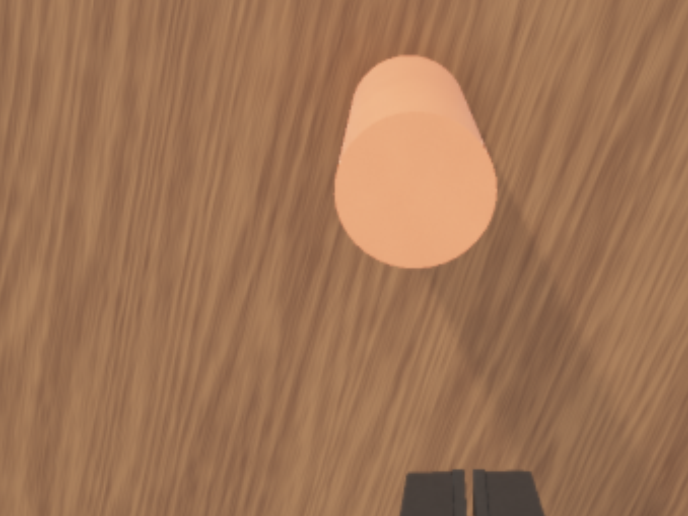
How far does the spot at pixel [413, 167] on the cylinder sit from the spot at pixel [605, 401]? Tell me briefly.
They're about 16.3 centimeters apart.
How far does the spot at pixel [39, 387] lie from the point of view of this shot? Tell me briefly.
Its depth is about 31.8 centimeters.
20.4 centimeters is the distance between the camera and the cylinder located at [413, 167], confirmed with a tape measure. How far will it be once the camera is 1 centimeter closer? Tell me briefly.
It works out to 19.4 centimeters.
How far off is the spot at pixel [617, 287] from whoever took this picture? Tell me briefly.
It's 31.2 centimeters away.
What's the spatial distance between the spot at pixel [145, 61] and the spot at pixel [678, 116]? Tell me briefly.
I get 18.6 centimeters.
